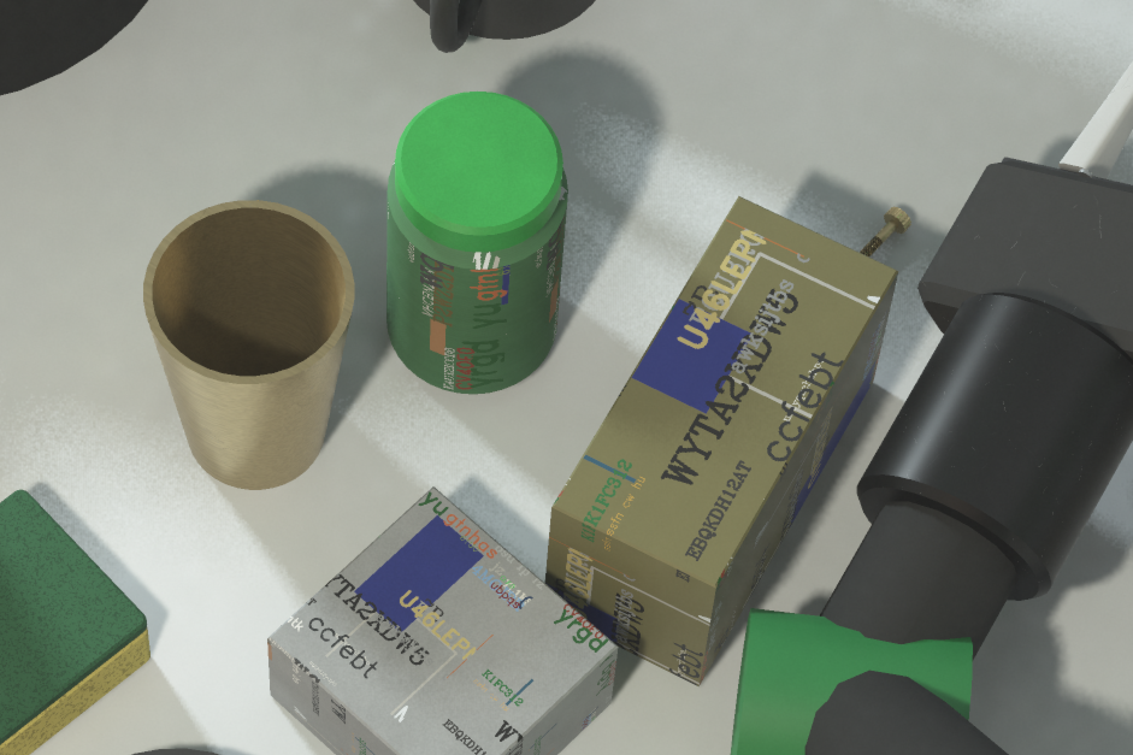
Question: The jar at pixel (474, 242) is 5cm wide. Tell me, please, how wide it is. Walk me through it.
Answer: Real size: about 5.0 cm (from the question)
There's nothing to calculate: the width is 5.0 cm.
